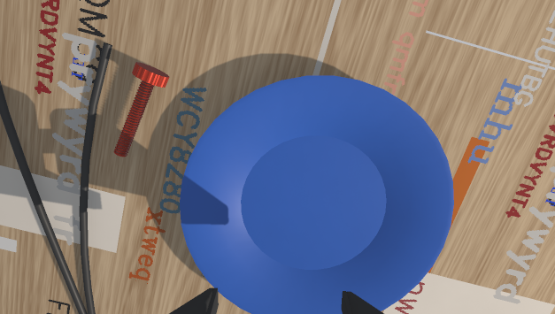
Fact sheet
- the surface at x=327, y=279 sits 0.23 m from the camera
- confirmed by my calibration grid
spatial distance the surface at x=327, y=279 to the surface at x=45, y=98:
0.208 m.
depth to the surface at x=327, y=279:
0.23 m.
